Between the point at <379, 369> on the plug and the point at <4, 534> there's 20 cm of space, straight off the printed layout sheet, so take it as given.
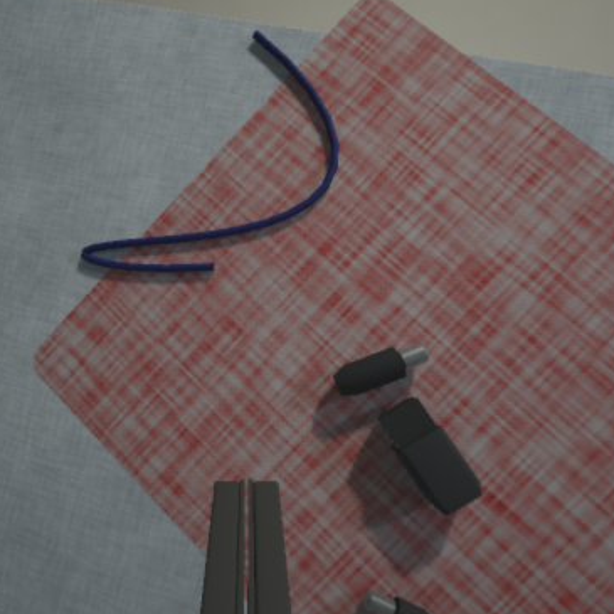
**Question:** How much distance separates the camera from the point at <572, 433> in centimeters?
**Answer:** 19

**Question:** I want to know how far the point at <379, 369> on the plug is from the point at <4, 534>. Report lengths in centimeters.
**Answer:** 20

